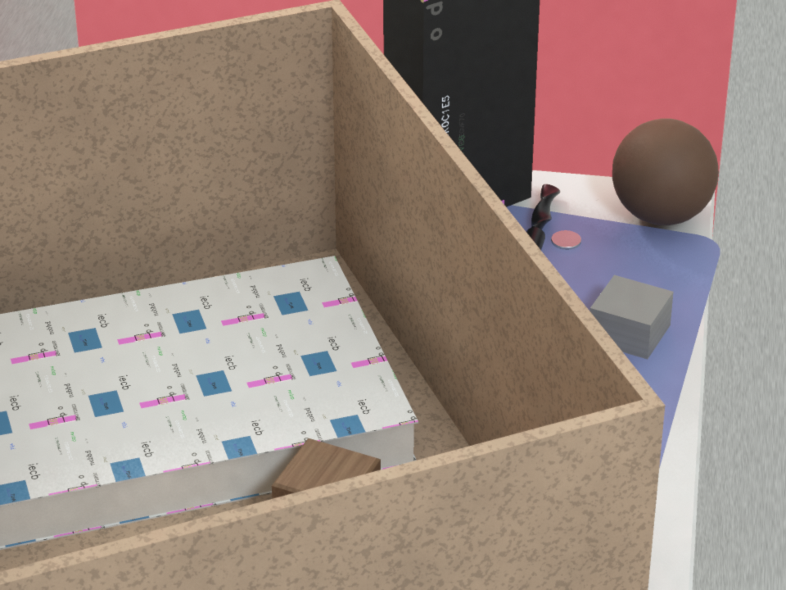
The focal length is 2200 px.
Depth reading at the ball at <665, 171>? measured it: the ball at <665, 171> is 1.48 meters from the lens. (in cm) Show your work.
Depth = 148.0 cm, as given
There's nothing to calculate: the depth is 148.0 cm.
